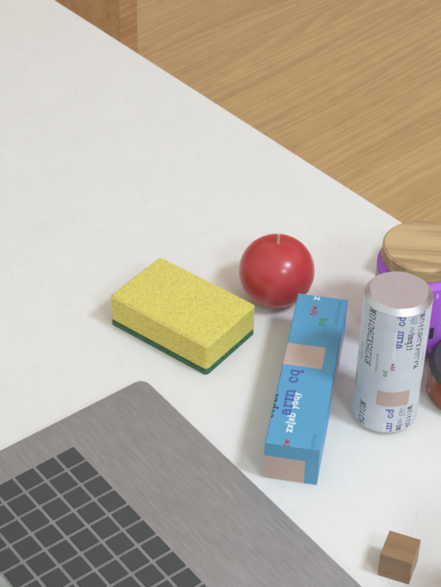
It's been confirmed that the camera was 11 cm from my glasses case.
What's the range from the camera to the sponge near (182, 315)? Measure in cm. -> Around 129.6 cm
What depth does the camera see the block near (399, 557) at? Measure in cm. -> Around 111.3 cm
